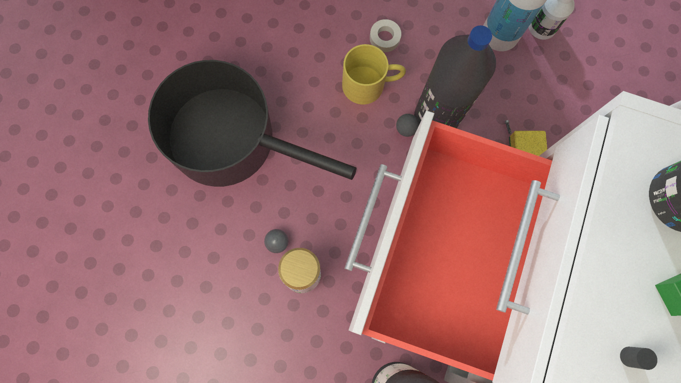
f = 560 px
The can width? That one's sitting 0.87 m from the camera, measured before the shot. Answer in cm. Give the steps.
Depth ~ 87.0 cm (as stated)
Edge pixels: (278, 270), (320, 270)
Span in the image = 320 - 278 = 42 px
True span = depth * span in the image / focal length = 87.0 * 42 / 560 = 6.5 cm
